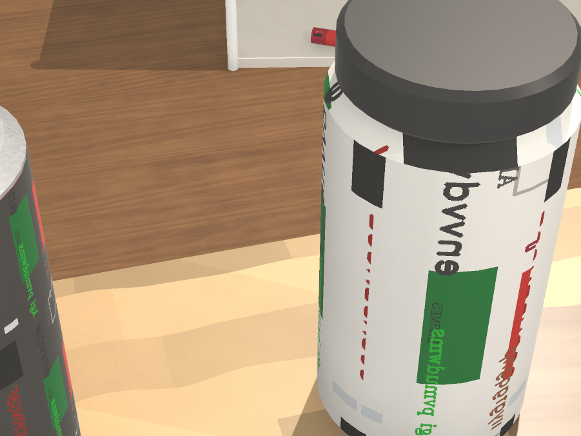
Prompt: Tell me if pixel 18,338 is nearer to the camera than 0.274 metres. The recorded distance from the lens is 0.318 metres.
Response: no

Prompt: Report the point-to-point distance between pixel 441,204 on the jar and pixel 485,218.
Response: 0.014 metres

